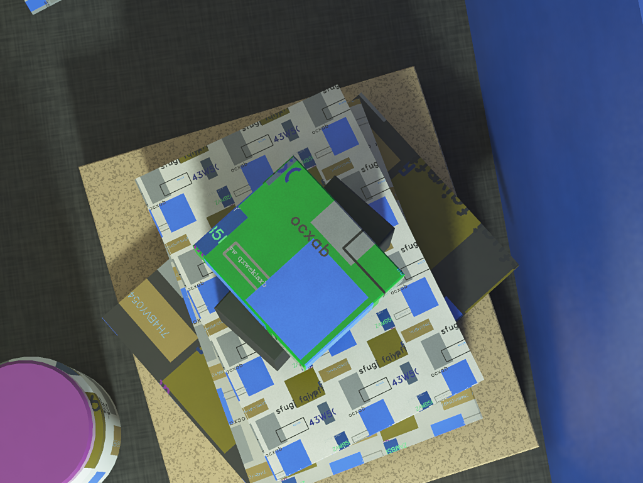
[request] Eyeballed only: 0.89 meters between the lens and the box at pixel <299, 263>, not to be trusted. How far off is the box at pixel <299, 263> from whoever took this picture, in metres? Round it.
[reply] Approx. 0.8 meters.
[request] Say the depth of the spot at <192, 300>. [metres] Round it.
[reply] Approx. 0.89 meters.
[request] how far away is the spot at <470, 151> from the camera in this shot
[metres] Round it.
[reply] Approx. 1.03 meters.
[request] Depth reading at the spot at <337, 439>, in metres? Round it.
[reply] Approx. 0.88 meters.
